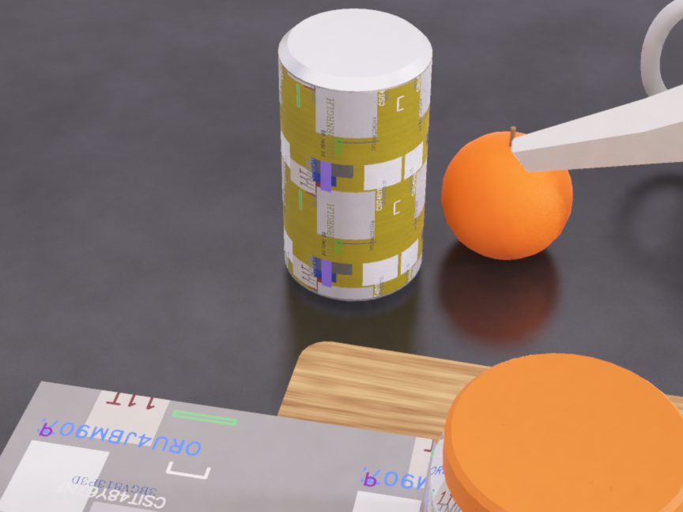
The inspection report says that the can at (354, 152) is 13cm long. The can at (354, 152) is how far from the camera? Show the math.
Actual span ≈ 13.0 cm (as stated)
Edge pixels: (355, 9), (355, 301)
Span in the image = 301 - 9 = 292 px
Focal length ≈ 1320 px
Distance from the camera = focal length × actual span / span in the image = 1320 × 13.0 / 292 = 58.8 cm
